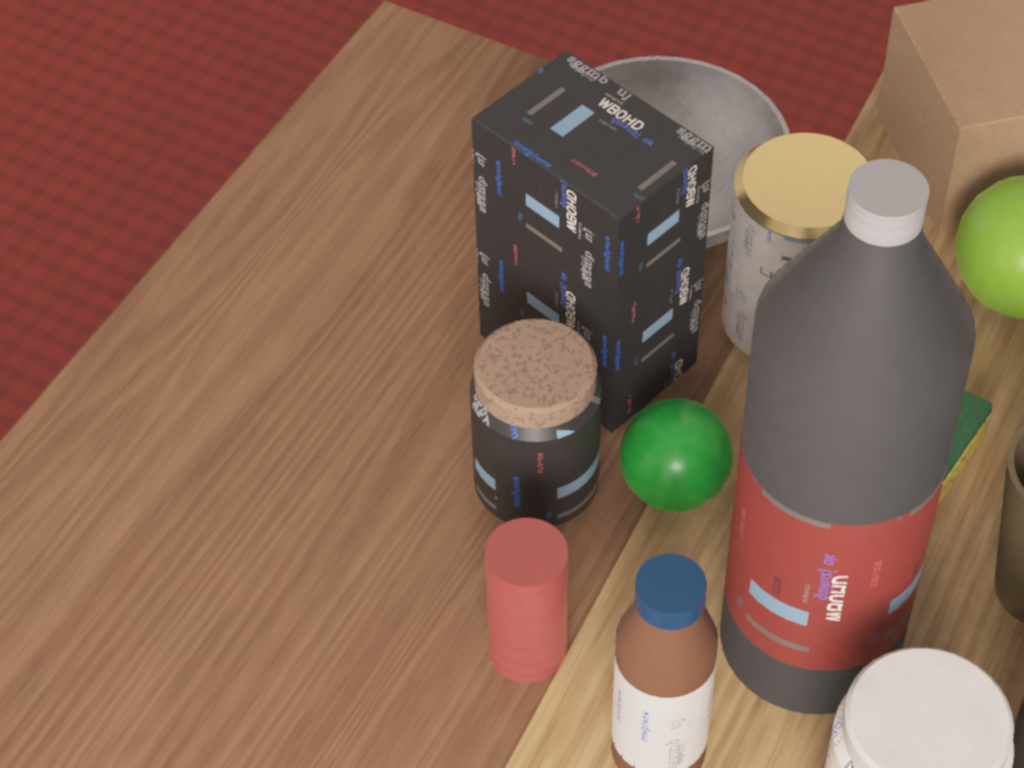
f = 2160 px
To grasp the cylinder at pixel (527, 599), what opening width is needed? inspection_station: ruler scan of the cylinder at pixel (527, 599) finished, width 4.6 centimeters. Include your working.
Actual size: about 4.6 cm (your figure)
So the width is 4.6 cm.
